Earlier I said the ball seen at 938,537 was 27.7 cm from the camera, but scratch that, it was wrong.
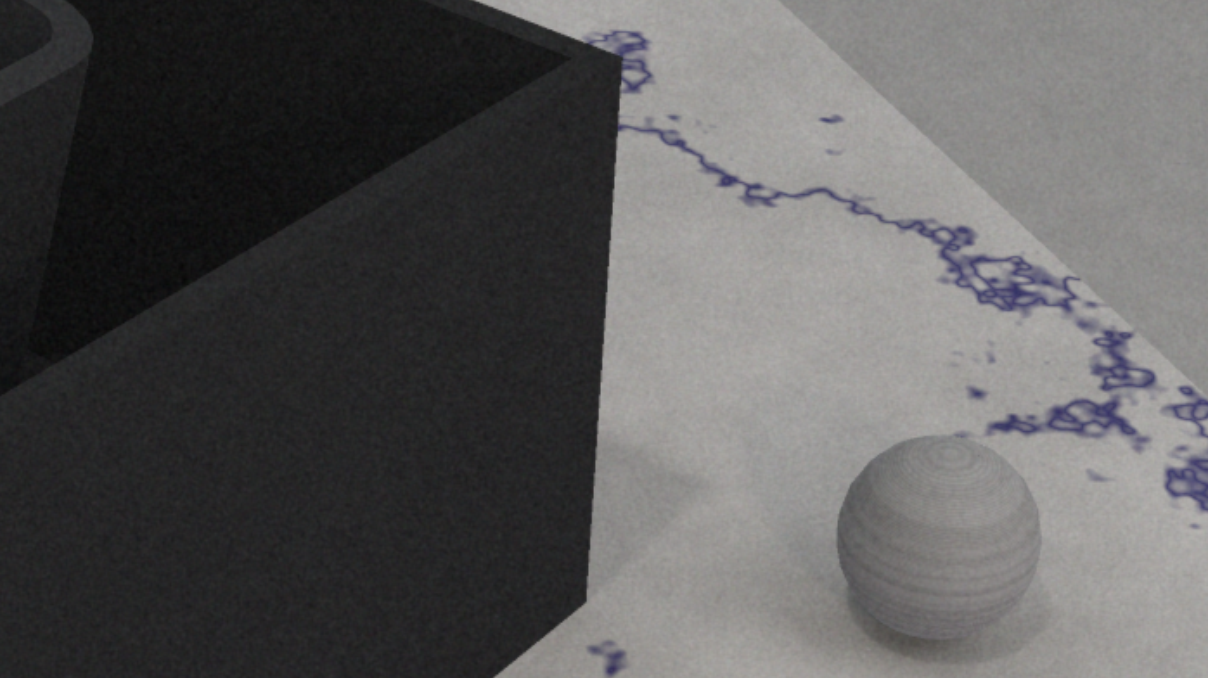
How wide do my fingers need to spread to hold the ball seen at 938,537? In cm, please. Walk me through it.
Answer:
Depth ≈ 59.6 cm
Edge pixels: (867, 465), (1011, 609)
Span in pixels = √((1011 − 867)² + (609 − 465)²) = 204 px
Focal length ≈ 3120 px
Actual span = depth × span in pixels ÷ focal length = 59.6 × 204 ÷ 3120 = 3.9 cm
